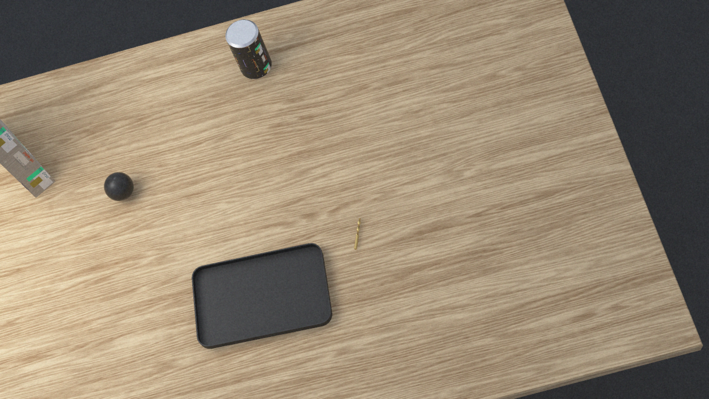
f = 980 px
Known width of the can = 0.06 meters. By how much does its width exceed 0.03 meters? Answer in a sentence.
Going by the figure you gave, it's 0.03 meters.
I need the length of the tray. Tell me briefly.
0.24 meters end to end.
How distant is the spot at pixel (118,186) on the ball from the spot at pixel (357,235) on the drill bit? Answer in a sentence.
I get 0.45 meters.
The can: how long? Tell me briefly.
0.12 meters.
